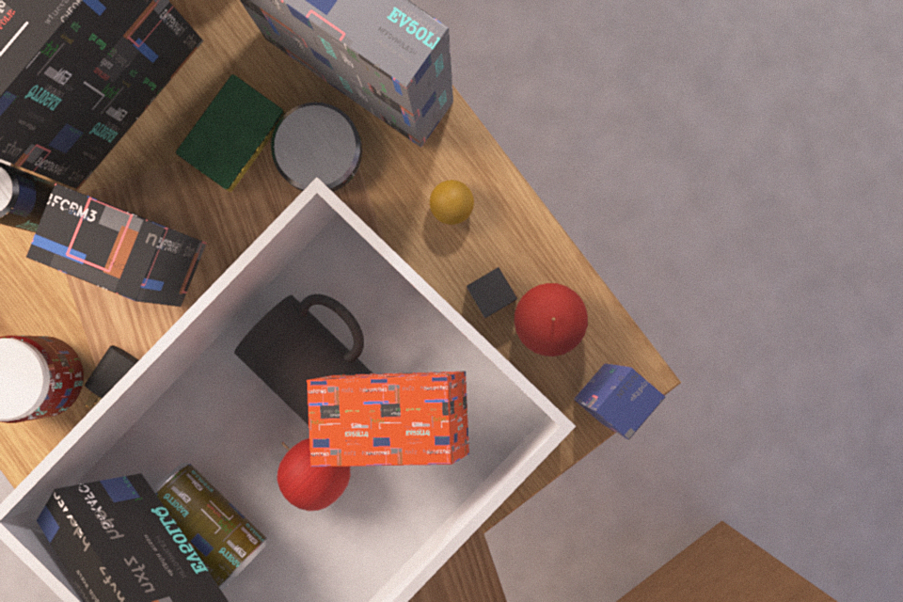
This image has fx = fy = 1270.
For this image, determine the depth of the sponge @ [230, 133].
Maybe 121 centimetres.

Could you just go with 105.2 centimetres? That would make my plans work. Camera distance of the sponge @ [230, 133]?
121 centimetres from the camera.

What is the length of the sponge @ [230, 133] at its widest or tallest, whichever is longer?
Maybe 9.3 centimetres.

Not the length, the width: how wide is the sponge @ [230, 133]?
6.5 centimetres

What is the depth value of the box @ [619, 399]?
Looks like 101.9 centimetres.

